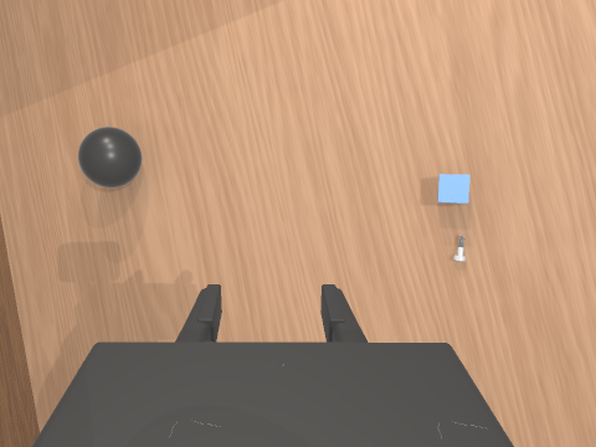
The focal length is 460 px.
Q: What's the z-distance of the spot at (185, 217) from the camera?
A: 50 centimeters
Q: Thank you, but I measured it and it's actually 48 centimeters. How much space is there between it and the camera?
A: 48 centimeters
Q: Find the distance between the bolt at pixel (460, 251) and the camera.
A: 40.2 centimeters
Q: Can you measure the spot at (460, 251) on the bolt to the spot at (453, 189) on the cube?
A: 5.5 centimeters
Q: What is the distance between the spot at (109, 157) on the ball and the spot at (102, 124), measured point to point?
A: 9.3 centimeters
